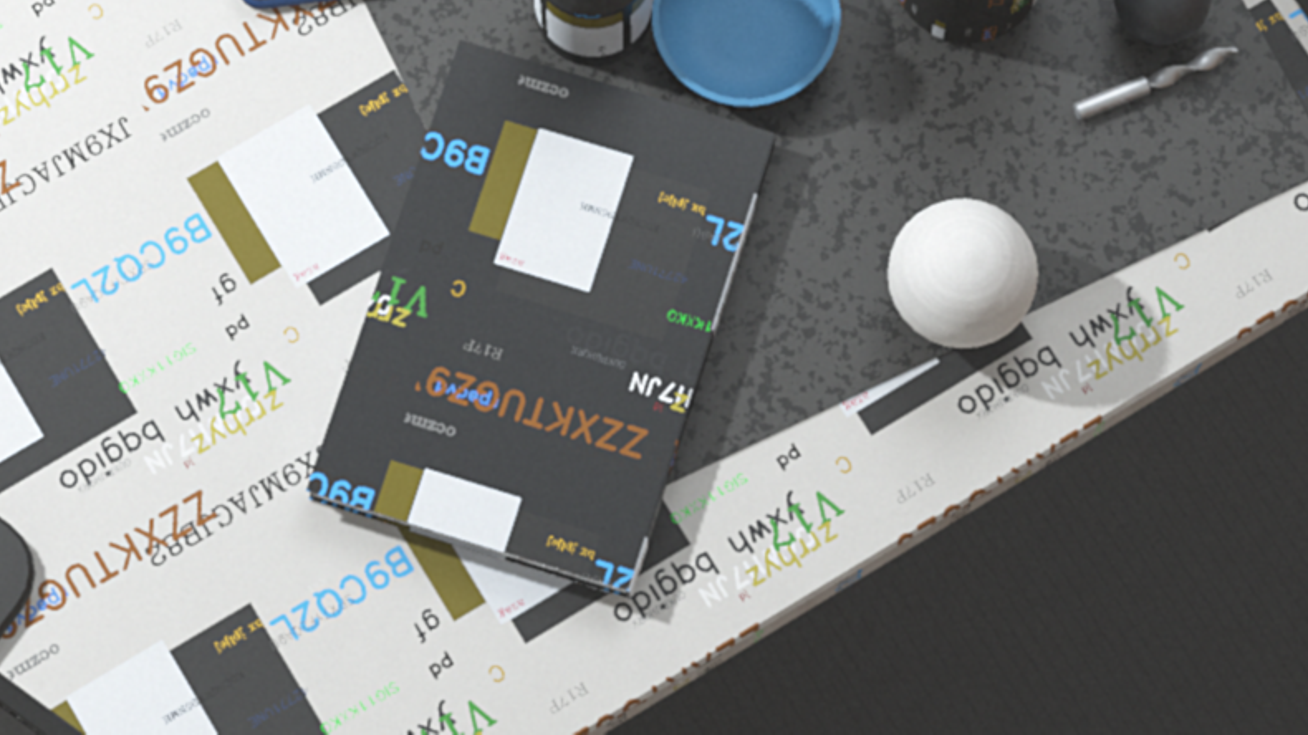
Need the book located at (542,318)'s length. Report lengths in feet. Approx. 0.7 feet.
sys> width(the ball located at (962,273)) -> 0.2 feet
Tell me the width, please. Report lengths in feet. 0.2 feet.
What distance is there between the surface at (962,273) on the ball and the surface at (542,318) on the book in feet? Approx. 0.6 feet.
